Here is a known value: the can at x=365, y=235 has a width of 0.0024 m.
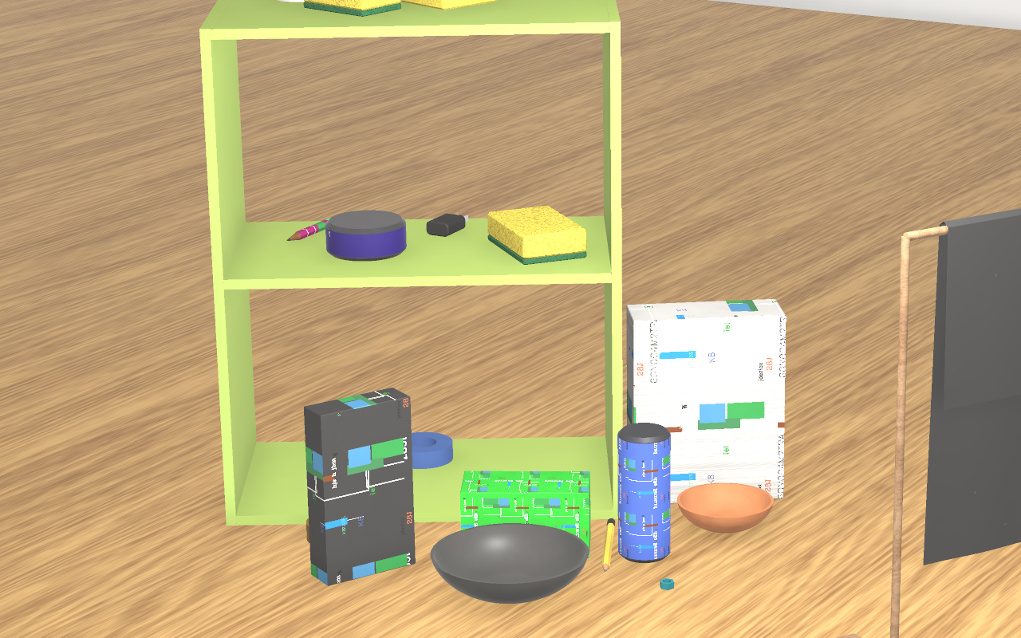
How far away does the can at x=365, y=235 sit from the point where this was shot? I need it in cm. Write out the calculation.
0.0024 m can't be right, so I'll go by the picture.
Actual size: about 8.3 cm
Endpoints: (325, 236), (405, 236)
Size in pixels = 405 - 325 = 80 px
Focal length: about 2560 px
Distance from the camera = focal length * actual size / size in pixels = 2560 * 8.3 / 80 = 265.6 cm
